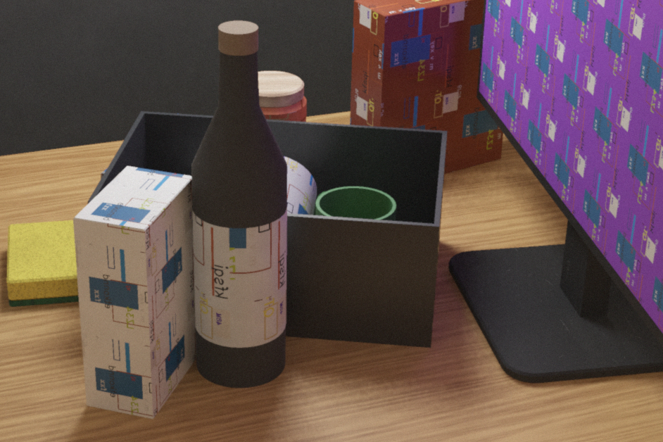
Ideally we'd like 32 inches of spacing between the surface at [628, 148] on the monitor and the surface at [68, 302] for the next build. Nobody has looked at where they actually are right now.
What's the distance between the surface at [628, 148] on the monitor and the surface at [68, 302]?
Taking depth into account, the surface at [628, 148] on the monitor and the surface at [68, 302] are 21 inches apart.
